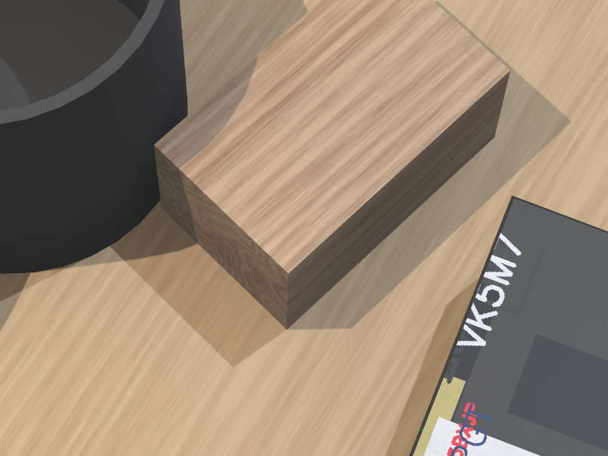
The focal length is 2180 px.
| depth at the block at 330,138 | 51cm. |
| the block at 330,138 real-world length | 8cm. |
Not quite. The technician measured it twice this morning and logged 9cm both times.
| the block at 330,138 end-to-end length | 9cm. |
